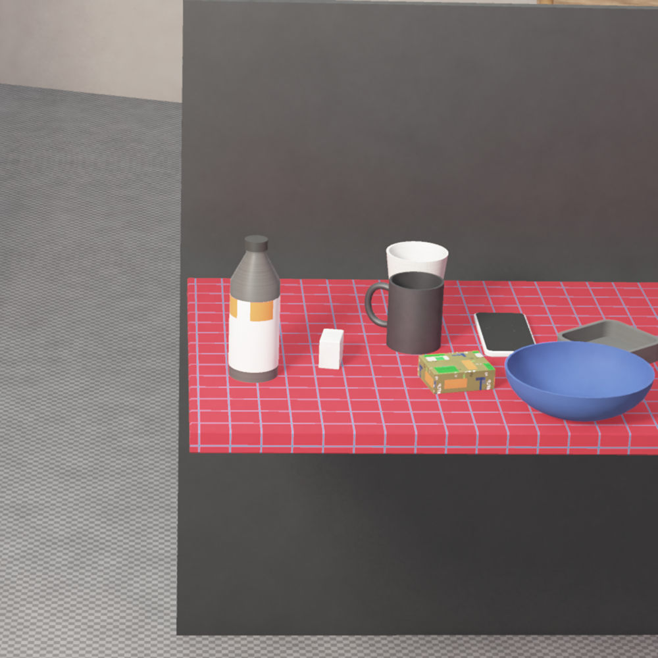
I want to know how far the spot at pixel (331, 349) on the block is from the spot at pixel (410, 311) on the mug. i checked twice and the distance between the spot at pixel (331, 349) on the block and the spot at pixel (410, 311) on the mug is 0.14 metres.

0.14 metres

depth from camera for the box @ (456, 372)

3.25 metres

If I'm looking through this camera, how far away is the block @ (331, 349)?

3.32 metres

